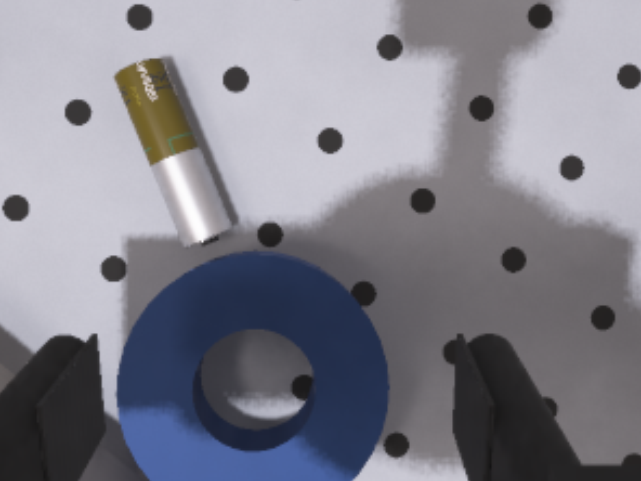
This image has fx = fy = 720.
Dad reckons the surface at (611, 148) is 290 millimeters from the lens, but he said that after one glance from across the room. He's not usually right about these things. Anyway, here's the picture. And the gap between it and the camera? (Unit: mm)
211 mm
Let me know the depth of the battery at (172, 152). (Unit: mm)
190 mm
